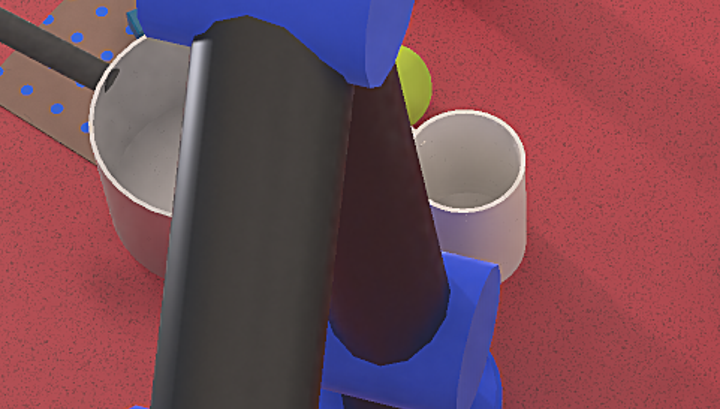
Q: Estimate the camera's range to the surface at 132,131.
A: about 213 cm
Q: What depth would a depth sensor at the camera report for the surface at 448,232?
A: about 200 cm
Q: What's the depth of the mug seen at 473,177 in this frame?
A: about 209 cm
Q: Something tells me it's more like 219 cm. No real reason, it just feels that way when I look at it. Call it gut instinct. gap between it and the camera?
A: about 209 cm
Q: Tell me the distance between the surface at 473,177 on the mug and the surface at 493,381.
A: about 17 cm
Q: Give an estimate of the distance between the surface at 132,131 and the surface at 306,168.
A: about 77 cm
